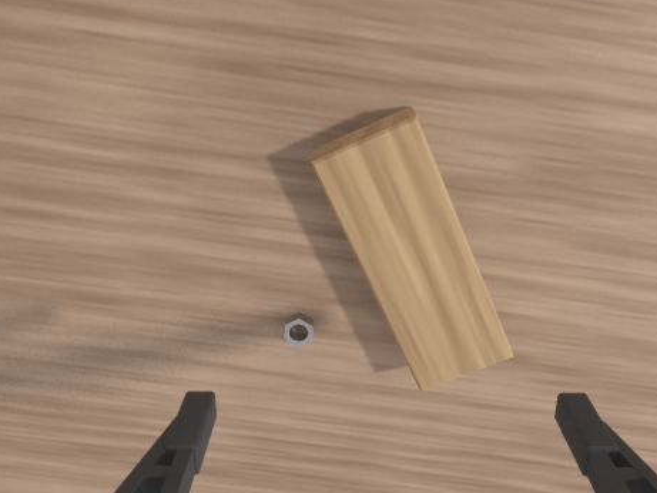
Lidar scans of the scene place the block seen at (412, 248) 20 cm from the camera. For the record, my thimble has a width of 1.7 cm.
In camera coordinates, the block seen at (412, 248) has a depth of 20 cm.
